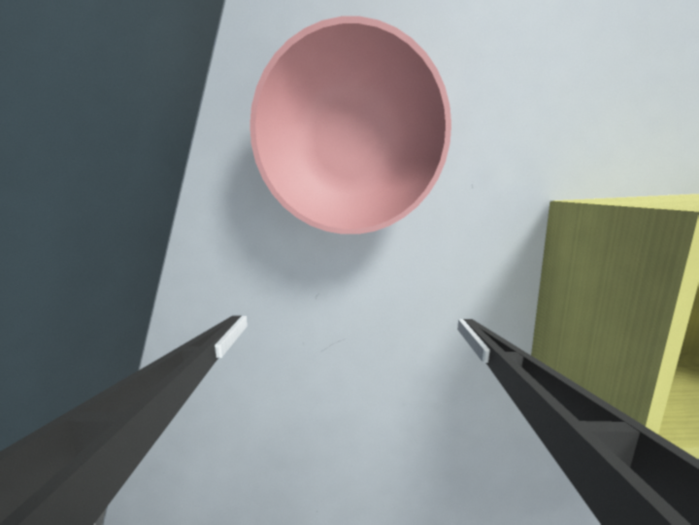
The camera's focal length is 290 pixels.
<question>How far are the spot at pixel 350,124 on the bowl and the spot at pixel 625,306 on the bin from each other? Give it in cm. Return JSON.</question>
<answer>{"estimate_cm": 17}</answer>
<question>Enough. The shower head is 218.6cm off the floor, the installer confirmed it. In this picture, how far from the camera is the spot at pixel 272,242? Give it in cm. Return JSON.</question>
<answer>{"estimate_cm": 19.9}</answer>
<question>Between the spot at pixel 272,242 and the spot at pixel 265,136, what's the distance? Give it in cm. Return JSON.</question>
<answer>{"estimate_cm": 6.7}</answer>
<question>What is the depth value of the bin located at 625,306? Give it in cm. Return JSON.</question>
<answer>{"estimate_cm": 13.9}</answer>
